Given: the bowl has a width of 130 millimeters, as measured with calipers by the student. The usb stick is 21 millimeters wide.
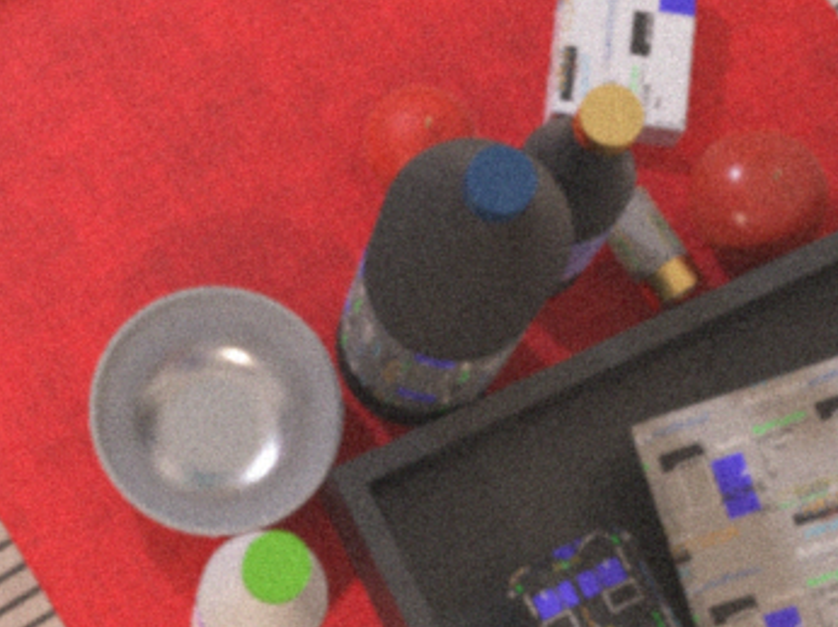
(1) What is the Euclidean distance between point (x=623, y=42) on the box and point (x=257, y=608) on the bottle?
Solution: 425 millimeters
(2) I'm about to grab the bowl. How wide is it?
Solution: 130 millimeters
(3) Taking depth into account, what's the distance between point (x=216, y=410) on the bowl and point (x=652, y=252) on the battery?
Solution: 247 millimeters
